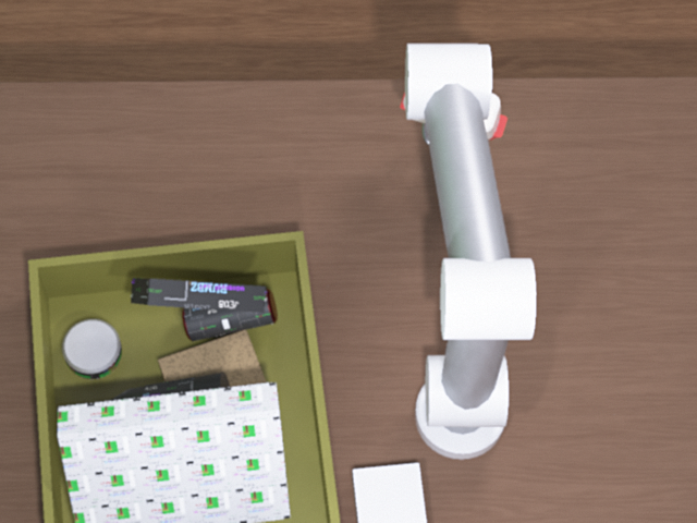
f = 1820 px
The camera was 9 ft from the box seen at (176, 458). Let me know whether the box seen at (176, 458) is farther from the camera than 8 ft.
yes
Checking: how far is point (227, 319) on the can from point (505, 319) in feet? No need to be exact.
2 ft
